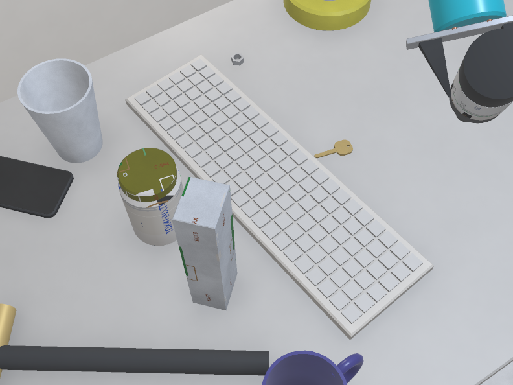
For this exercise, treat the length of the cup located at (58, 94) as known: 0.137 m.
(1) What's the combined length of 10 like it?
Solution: 1.37 m
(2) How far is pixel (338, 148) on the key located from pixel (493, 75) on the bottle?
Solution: about 0.308 m
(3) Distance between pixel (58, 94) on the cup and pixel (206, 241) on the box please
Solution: about 0.374 m
